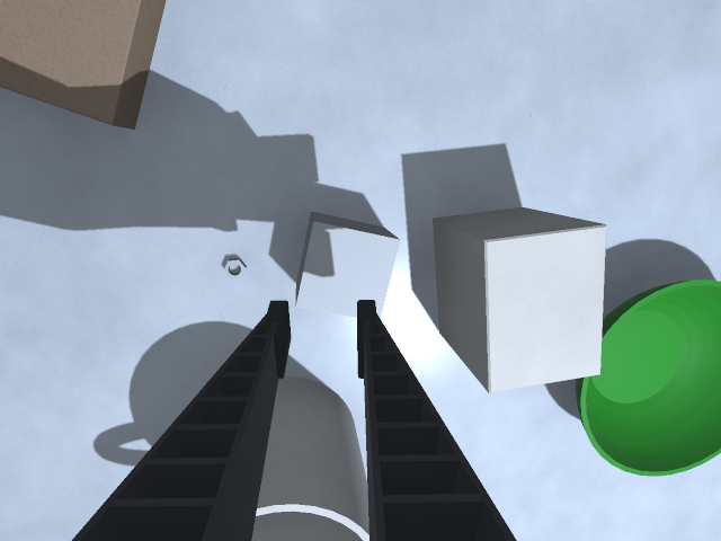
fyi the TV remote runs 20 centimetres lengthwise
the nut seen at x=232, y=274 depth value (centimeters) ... 23
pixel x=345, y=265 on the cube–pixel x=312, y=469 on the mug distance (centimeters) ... 9
